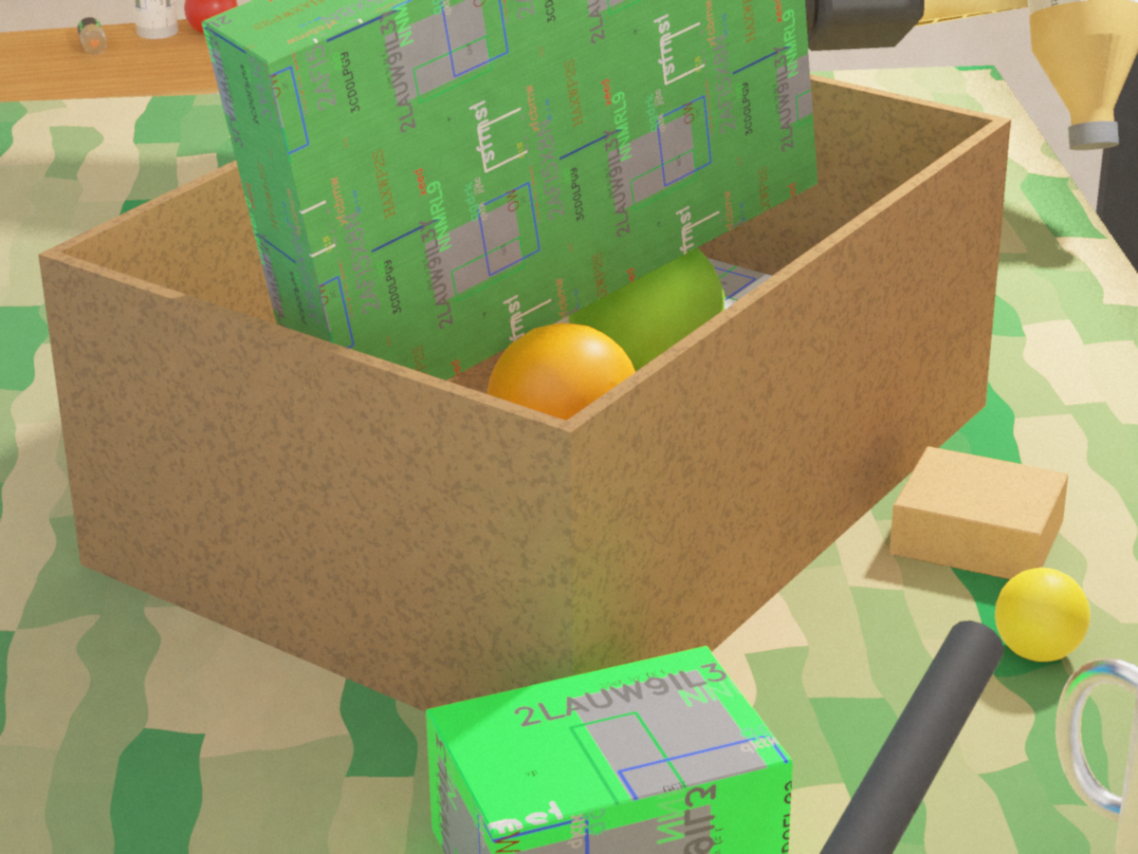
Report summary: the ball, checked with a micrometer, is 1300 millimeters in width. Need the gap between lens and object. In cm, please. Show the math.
1300 millimeters can't be right, so I'll go by the picture.
Real size ≈ 4.2 cm
Edges: (996, 614), (1090, 614)
Apparent size = 1090 - 996 = 94 px
Focal length ≈ 2270 px
Distance from the camera = focal length × real size / apparent size = 2270 × 4.2 / 94 = 101.4 cm
